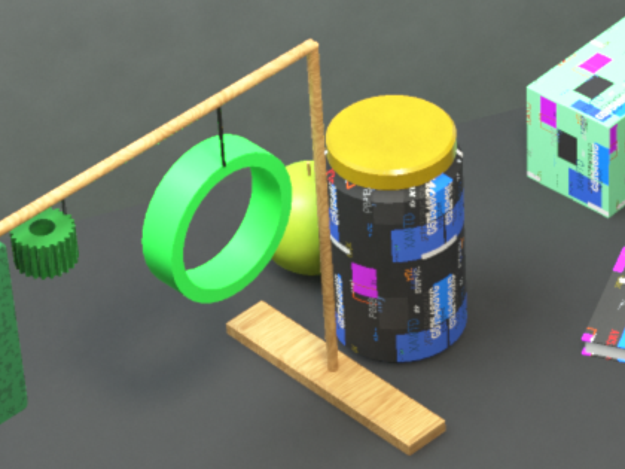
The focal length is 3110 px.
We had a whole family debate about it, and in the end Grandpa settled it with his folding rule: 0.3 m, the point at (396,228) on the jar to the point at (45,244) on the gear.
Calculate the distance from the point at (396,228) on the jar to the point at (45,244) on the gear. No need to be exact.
Straight line: 0.3 m.
